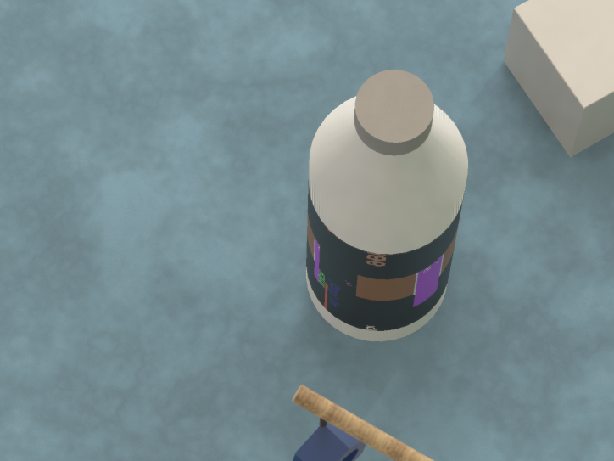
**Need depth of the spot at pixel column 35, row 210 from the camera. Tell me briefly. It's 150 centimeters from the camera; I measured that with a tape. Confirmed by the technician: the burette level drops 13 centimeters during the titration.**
The z-distance from the camera to the spot at pixel column 35, row 210 is 150 centimeters.

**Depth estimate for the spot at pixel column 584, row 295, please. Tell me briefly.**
The camera sees the spot at pixel column 584, row 295 at a depth of 148.5 centimeters.

